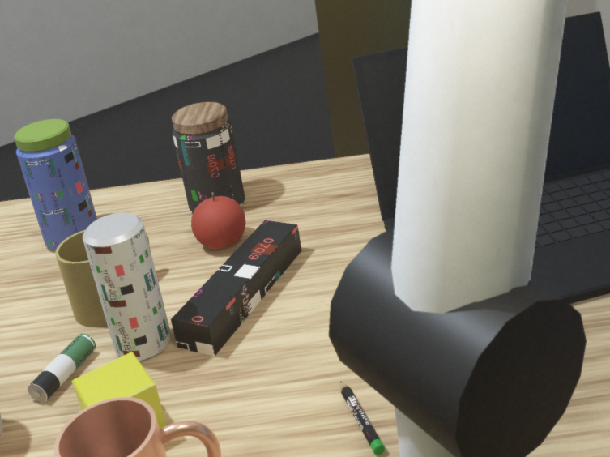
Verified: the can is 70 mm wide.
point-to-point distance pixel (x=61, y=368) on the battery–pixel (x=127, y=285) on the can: 137 mm.
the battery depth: 989 mm.
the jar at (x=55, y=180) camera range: 1232 mm.
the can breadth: 70 mm.
